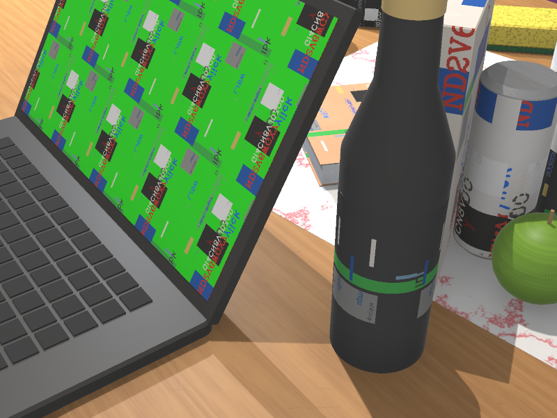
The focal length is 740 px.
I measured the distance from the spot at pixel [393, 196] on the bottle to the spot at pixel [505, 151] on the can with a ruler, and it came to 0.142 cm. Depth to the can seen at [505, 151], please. I'd estimate 0.477 m.
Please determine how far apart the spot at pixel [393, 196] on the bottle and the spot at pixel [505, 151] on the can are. Roughly 0.142 m. The 0.142 cm figure must have the wrong number or unit.
